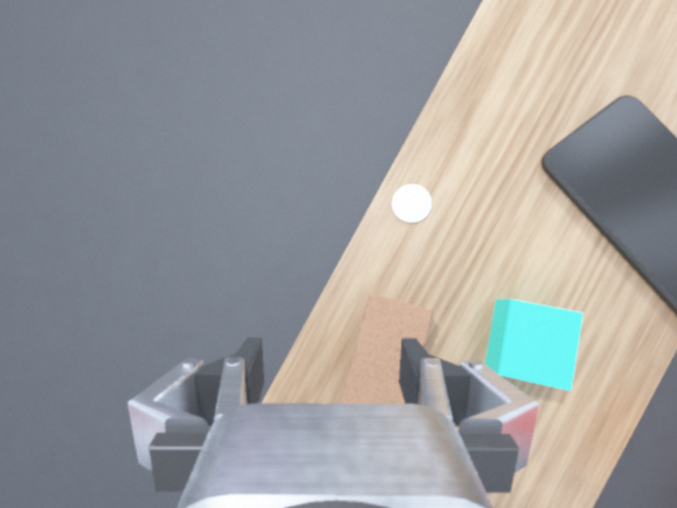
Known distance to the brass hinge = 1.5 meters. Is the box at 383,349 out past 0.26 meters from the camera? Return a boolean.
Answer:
false
